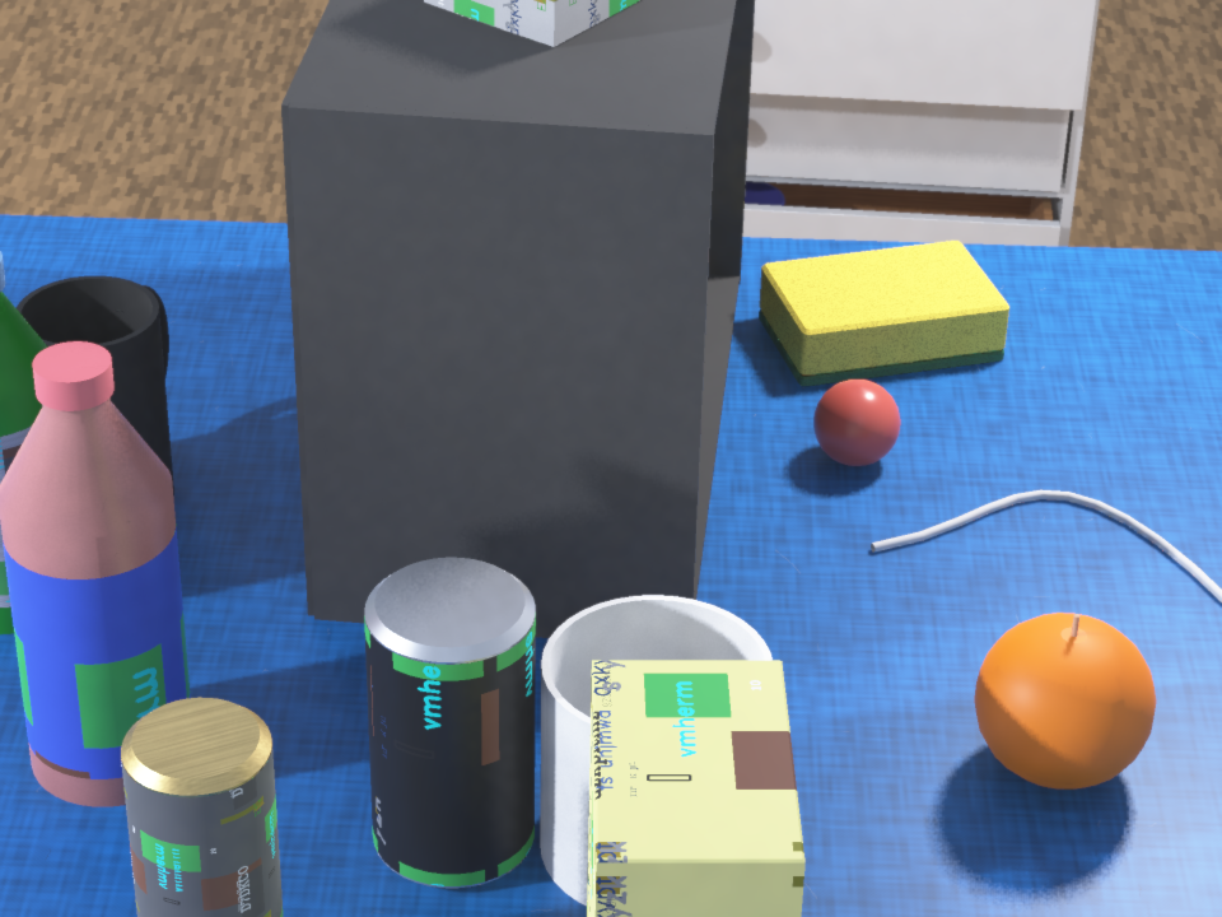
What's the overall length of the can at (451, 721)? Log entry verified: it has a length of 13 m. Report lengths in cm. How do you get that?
13 m can't be right, so I'll go by the picture.
Distance from the camera ≈ 108.8 cm
Edges: (449, 558), (449, 888)
Size in the image = 888 − 558 = 330 px
Focal length ≈ 2750 px
Actual size = distance from the camera × size in the image / focal length = 108.8 × 330 / 2750 = 13.1 cm
